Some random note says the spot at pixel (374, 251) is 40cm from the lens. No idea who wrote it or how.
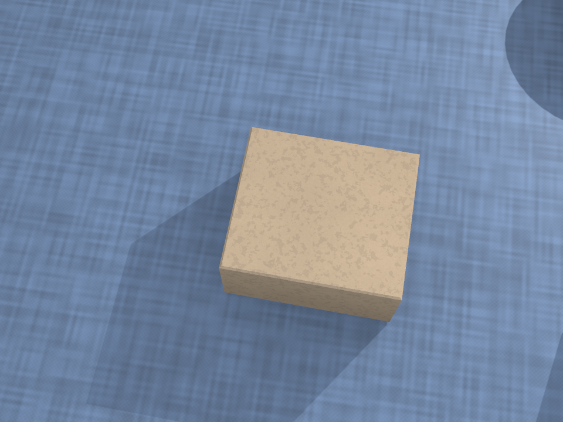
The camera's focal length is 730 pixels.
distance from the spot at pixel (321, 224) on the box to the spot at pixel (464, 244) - 7cm
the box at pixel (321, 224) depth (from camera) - 28cm
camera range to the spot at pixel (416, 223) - 32cm
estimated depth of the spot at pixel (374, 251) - 28cm
